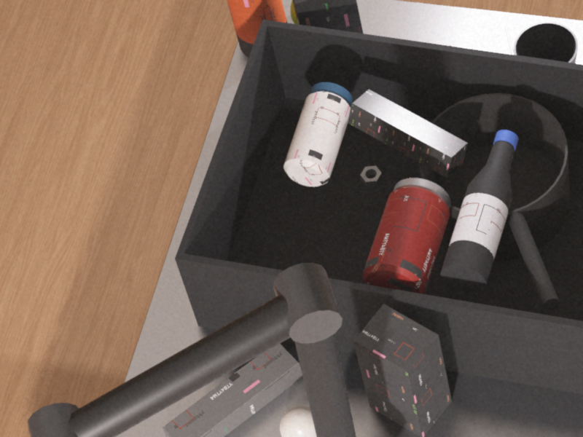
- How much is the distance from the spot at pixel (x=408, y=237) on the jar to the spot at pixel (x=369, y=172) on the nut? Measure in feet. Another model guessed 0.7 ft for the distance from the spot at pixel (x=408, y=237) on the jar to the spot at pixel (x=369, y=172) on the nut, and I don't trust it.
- Just about 0.9 ft.
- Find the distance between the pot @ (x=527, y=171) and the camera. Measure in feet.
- Roughly 11.5 ft from the viewpoint.
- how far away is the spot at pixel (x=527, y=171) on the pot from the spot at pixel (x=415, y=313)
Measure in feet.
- That's roughly 1.2 ft.
